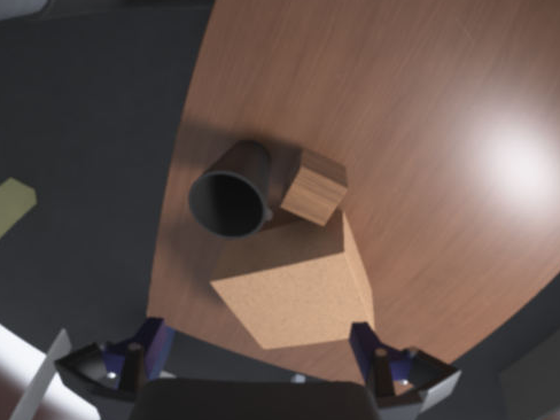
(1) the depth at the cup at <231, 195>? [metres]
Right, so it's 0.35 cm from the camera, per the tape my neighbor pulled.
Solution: It looks closer to 0.35 m, so I'd double-check that 0.35 cm.
